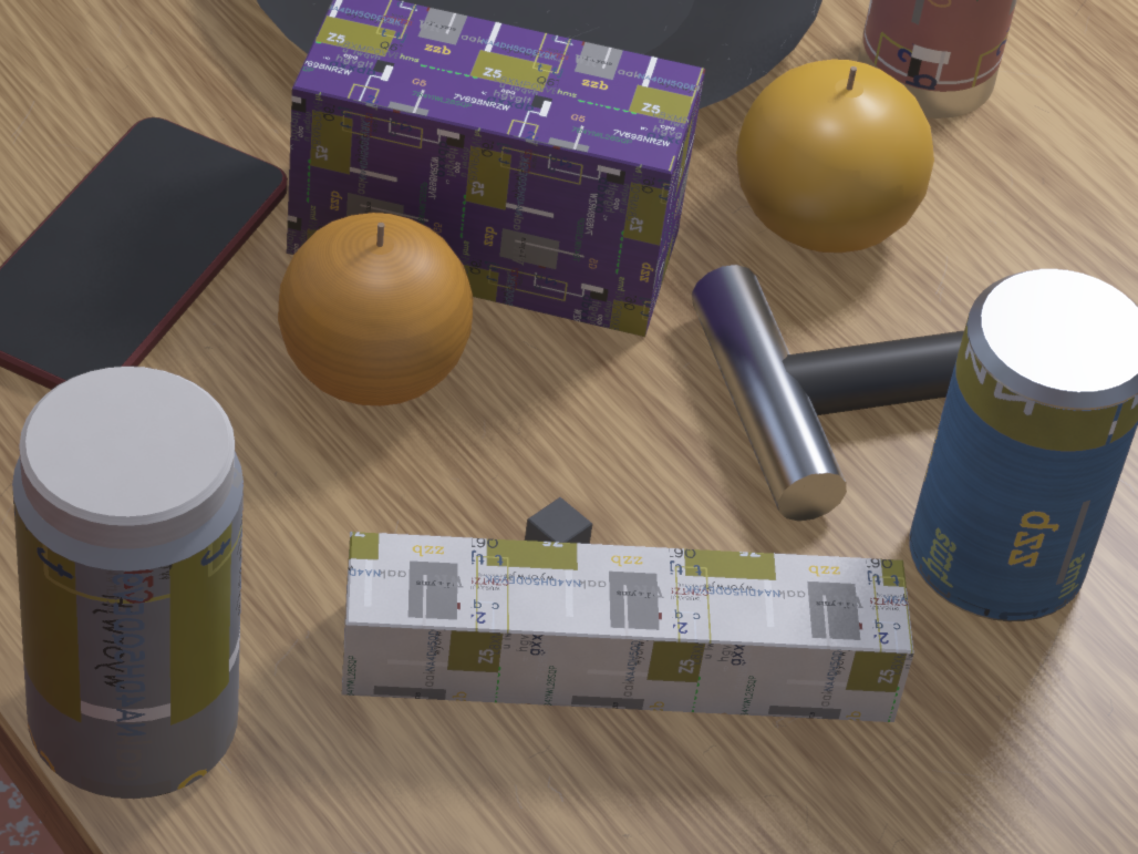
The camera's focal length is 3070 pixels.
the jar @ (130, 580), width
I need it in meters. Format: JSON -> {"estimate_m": 0.071}
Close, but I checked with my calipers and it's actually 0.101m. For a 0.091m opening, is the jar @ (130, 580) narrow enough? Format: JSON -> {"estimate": false}
